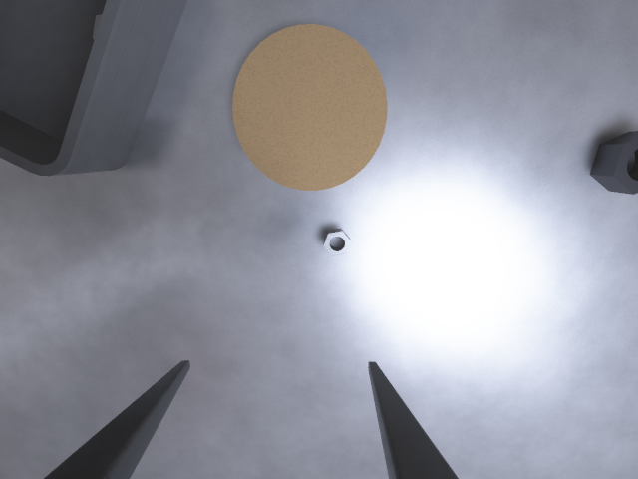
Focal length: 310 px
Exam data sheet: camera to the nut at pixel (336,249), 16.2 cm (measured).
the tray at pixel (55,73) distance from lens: 14.1 cm
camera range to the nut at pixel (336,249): 16.2 cm
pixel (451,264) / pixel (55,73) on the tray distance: 21.2 cm
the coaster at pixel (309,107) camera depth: 14.4 cm
